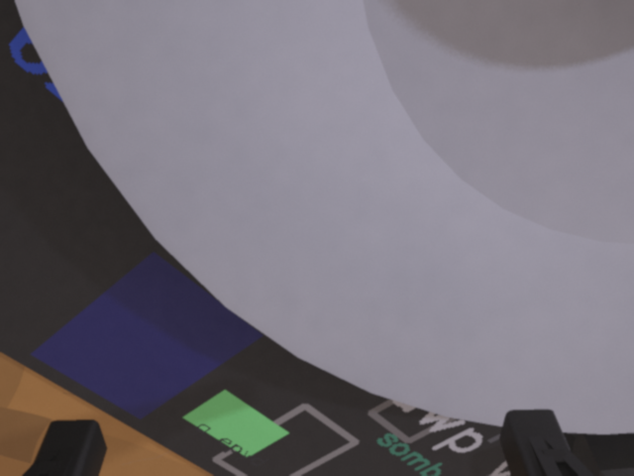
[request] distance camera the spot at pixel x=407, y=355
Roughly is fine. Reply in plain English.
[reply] Maybe 15 centimetres.
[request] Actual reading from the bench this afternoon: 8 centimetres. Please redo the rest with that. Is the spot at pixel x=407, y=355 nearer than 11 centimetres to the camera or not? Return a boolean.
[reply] true
